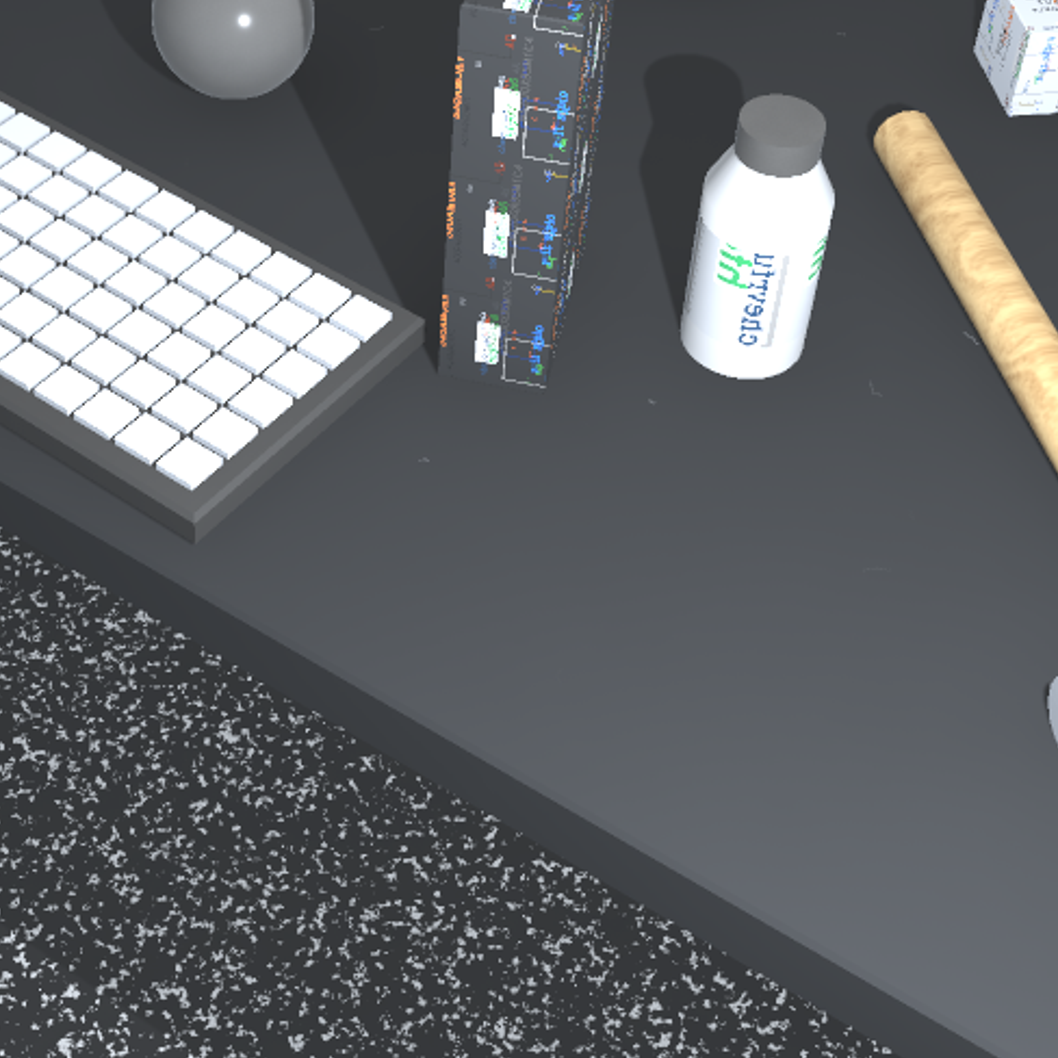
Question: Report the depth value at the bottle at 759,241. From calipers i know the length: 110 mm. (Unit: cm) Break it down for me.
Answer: True size ≈ 11.0 cm (your figure)
Endpoints: (732, 376), (788, 96)
Size in the image = √((788 − 732)² + (376 − 96)²) = 286 px
Focal length ≈ 2250 px
Depth = focal length × true size ÷ size in the image = 2250 × 11.0 ÷ 286 = 86.5 cm
